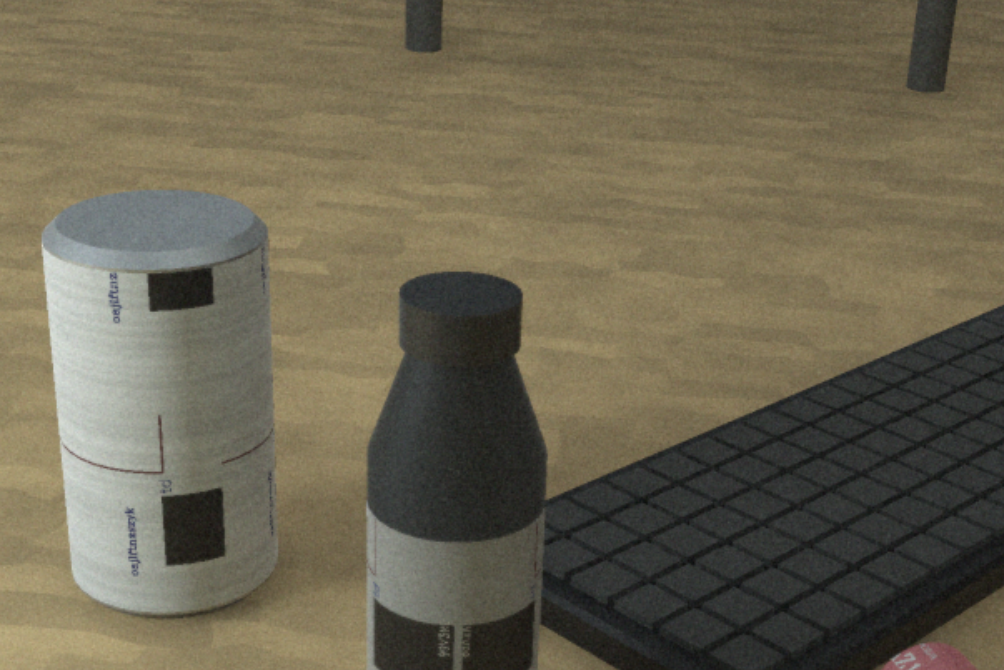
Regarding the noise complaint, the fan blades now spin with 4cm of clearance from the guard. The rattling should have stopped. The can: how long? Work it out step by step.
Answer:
Depth ≈ 50.4 cm
Endpoints: (153, 190), (167, 616)
Size in the image = √((167 − 153)² + (616 − 190)²) = 426 px
Focal length ≈ 1630 px
True size = depth × size in the image ÷ focal length = 50.4 × 426 ÷ 1630 = 13.2 cm
